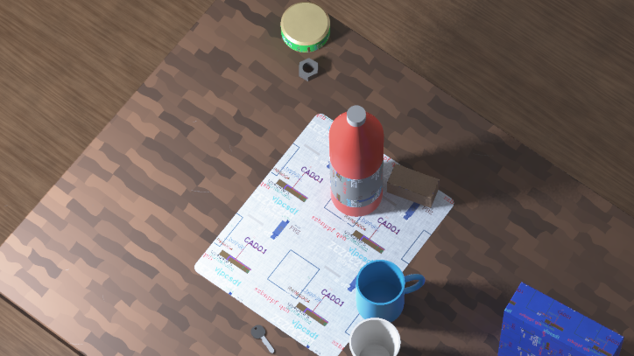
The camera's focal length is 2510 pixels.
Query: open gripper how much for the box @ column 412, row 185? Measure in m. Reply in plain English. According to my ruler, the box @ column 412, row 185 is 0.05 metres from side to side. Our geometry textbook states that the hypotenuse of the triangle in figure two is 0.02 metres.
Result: 0.05 metres, going by the figure you gave.
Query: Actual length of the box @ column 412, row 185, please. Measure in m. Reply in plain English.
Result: It's 0.08 metres long.
